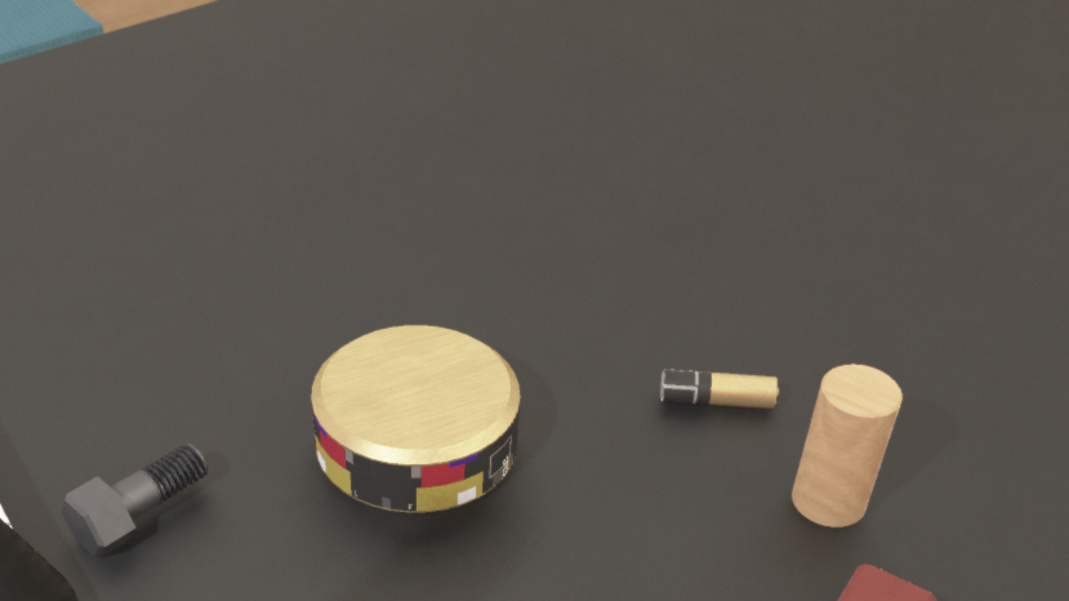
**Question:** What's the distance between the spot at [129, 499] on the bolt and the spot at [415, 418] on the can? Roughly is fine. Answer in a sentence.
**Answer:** It's about 11 centimeters.

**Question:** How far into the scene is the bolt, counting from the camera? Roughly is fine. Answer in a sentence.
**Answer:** The depth is 51 centimeters.

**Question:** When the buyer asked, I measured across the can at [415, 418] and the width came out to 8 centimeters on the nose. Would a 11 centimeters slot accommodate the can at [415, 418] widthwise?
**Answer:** yep

